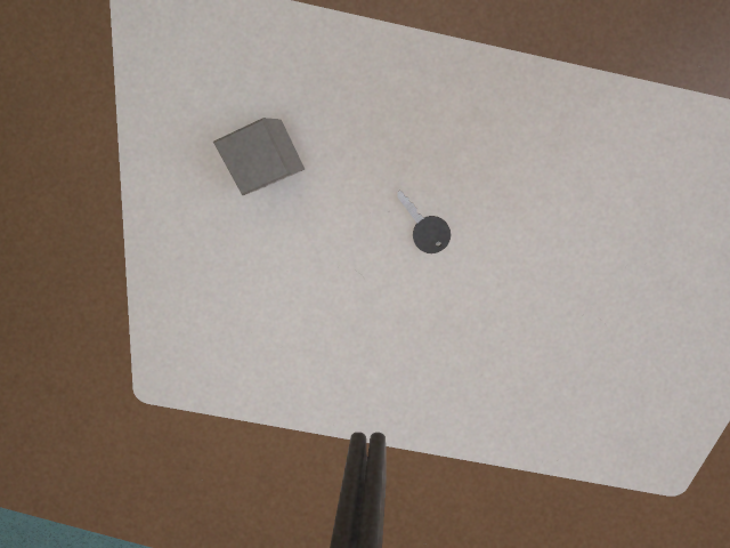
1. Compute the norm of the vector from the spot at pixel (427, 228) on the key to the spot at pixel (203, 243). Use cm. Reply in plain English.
Straight-line distance, the spot at pixel (427, 228) on the key to the spot at pixel (203, 243): 16.5 centimeters.
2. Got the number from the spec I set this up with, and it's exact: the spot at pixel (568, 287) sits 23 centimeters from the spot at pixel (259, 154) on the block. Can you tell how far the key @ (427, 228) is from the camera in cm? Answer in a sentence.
The key @ (427, 228) has a depth from the camera of 26.6 centimeters.
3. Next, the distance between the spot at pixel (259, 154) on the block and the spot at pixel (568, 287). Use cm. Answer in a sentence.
The segment joining the spot at pixel (259, 154) on the block and the spot at pixel (568, 287) has a length of 23 centimeters.
